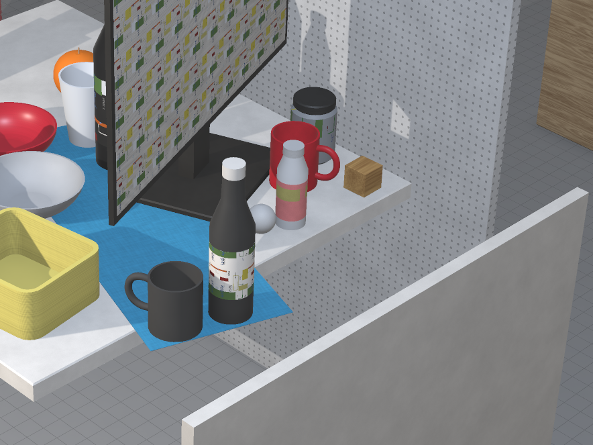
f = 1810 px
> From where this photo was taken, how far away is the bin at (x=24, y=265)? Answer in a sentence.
The depth of the bin at (x=24, y=265) is 2.49 meters.
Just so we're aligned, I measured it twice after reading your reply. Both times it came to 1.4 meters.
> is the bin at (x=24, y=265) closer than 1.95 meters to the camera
Yes
